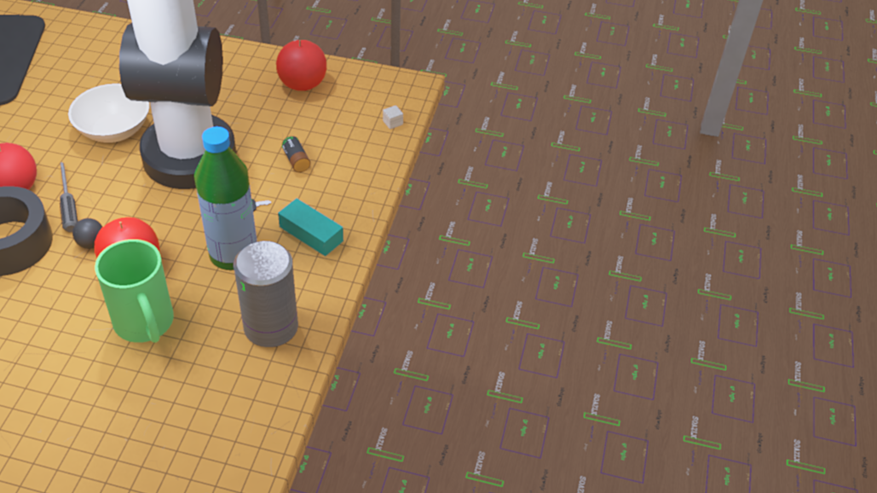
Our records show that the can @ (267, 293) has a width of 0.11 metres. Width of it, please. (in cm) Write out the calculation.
Actual span ≈ 11.0 cm (from the question)
There's nothing to calculate: the width is 11.0 cm.
